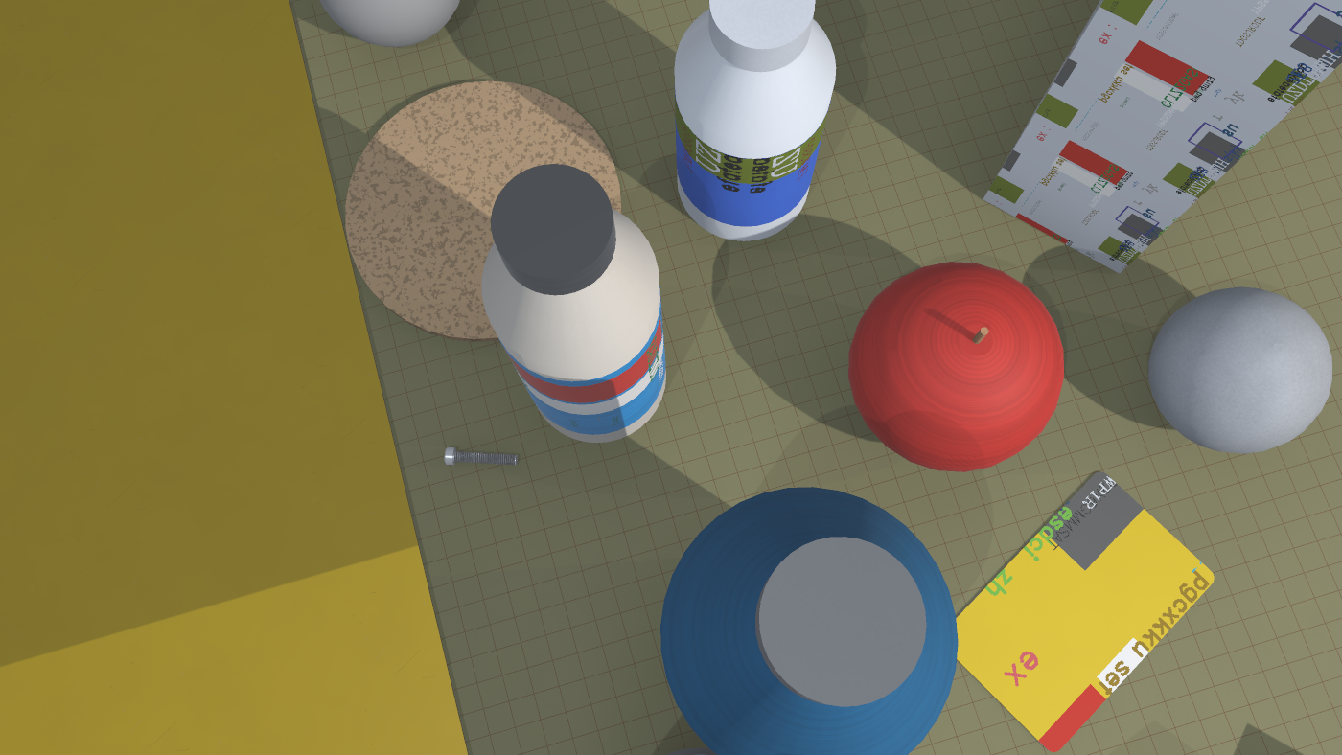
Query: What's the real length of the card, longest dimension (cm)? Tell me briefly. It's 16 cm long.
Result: From what you told me, 16 cm.
